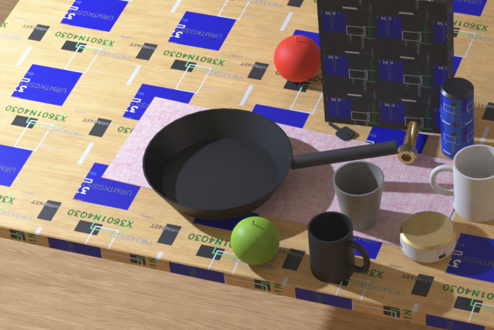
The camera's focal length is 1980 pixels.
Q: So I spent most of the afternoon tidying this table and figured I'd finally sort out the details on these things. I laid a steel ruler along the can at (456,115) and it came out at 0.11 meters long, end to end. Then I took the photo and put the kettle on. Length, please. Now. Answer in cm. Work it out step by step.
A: Physical size ≈ 11.0 cm (as stated)
So the length is 11.0 cm.
